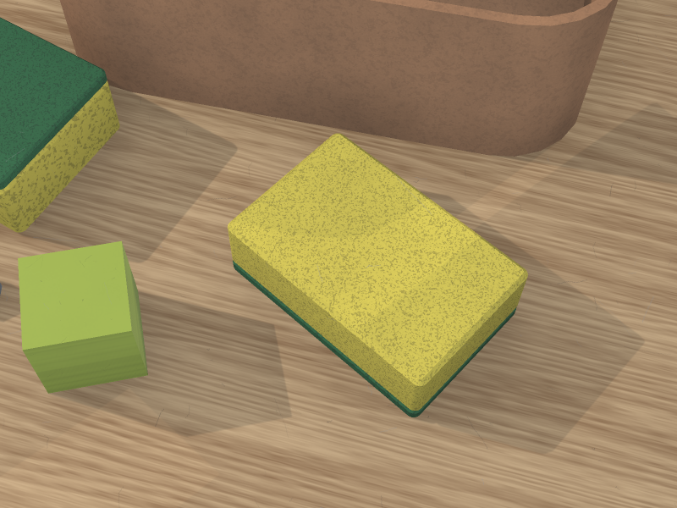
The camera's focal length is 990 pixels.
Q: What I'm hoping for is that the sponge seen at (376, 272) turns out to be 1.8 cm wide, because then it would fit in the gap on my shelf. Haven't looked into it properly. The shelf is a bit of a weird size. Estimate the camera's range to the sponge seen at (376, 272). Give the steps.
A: Physical size ≈ 7.4 cm
Opposite edges: (314, 336), (430, 199)
Apparent size = √((430 − 314)² + (336 − 199)²) = 180 px
Depth = focal length × physical size ÷ apparent size = 990 × 7.4 ÷ 180 = 40.7 cm
